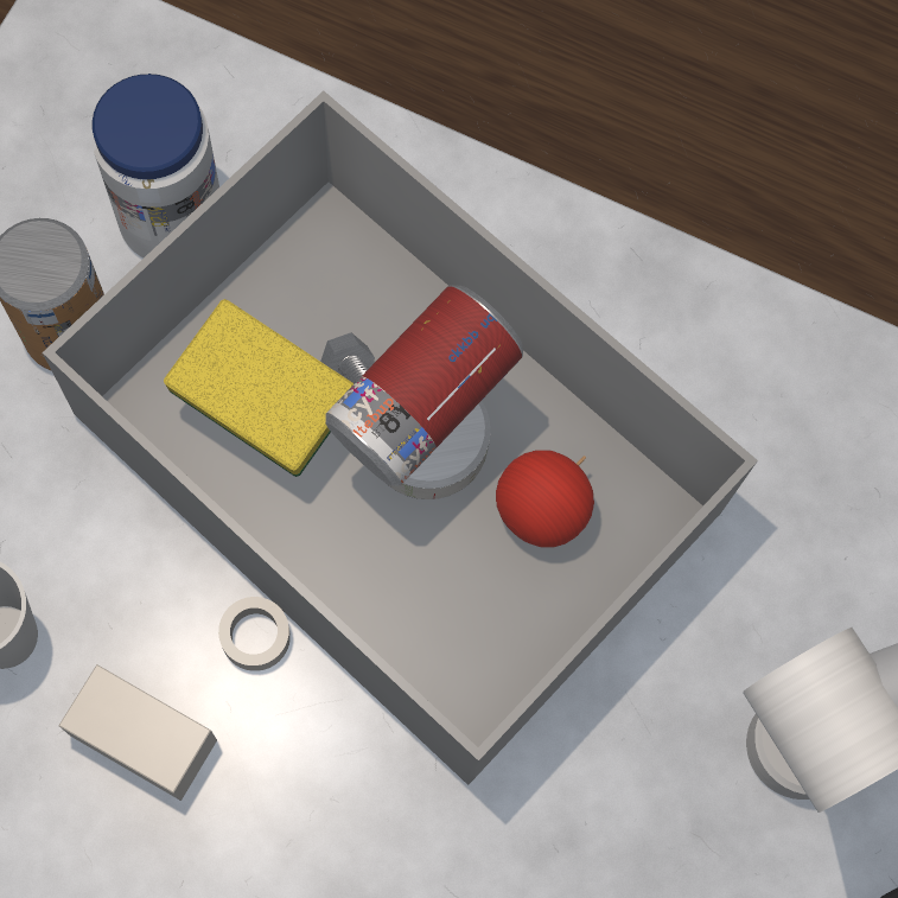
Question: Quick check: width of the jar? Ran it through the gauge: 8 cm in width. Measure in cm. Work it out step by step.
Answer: Actual span = 8.0 cm (from the question)
No estimate is needed, so the answer is 8.0 cm.
